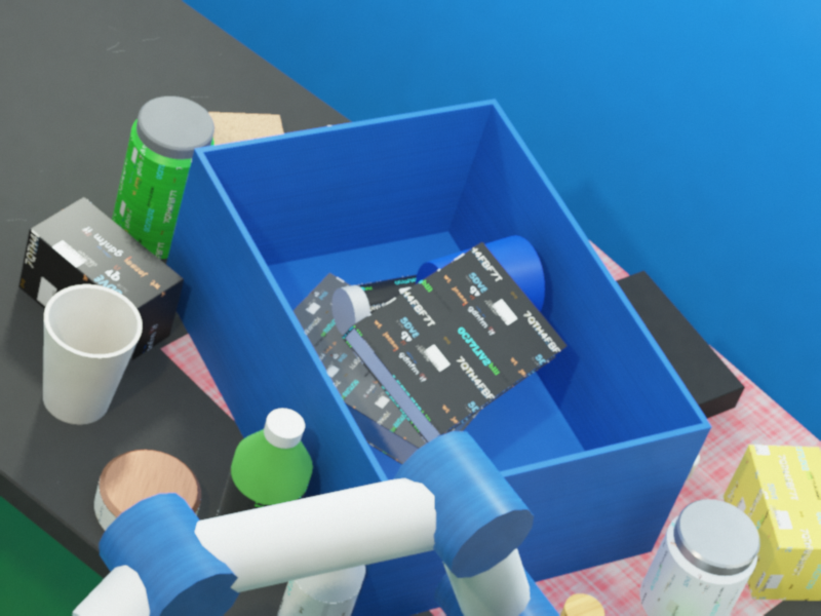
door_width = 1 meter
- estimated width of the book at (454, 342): 0.12 meters
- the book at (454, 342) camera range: 2.28 meters
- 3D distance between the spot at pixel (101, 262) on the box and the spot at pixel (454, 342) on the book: 0.31 meters
